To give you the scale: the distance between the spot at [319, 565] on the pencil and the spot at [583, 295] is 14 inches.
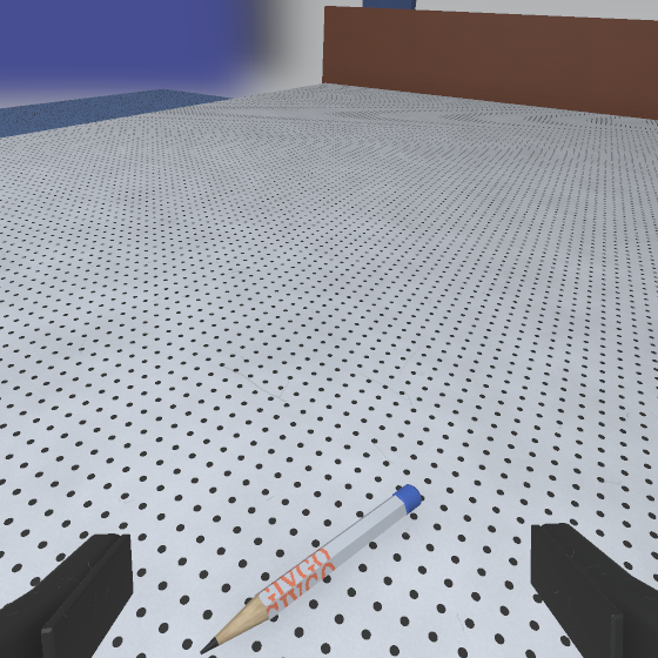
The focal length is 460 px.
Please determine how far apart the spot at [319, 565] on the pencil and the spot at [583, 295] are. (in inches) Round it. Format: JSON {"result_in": 14}
